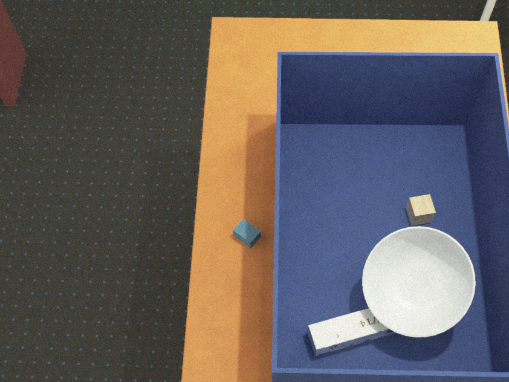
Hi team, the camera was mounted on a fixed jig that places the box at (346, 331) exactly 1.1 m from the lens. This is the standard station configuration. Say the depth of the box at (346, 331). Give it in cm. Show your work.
Distance from the camera ≈ 110.0 cm, as given
There's nothing to calculate: the depth is 110.0 cm.
